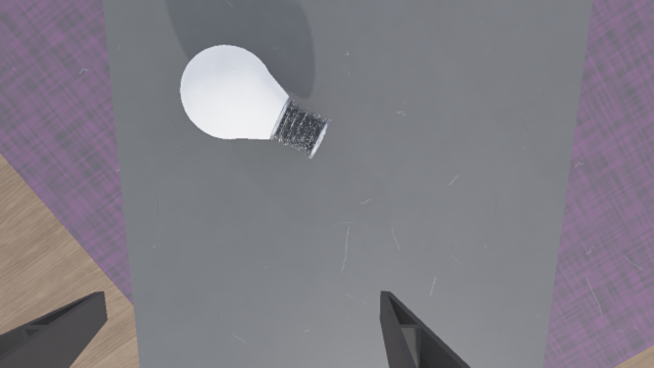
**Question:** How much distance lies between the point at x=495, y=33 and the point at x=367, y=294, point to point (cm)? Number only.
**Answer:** 18.4

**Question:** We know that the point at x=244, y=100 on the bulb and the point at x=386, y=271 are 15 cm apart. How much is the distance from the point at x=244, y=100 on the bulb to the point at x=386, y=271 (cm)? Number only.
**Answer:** 15

